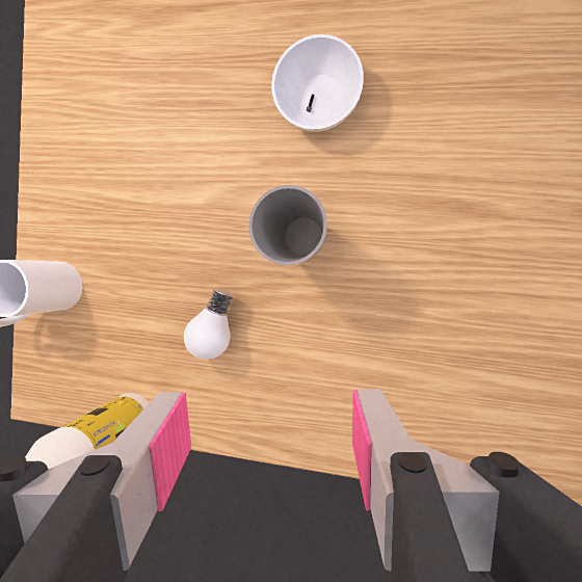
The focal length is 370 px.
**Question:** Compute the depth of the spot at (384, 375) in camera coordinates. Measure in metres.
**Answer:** 0.433

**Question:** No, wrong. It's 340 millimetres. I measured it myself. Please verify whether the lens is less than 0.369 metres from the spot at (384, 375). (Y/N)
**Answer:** Y

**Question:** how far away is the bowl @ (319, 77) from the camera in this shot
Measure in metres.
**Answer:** 0.334

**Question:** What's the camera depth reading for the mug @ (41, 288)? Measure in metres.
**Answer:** 0.338

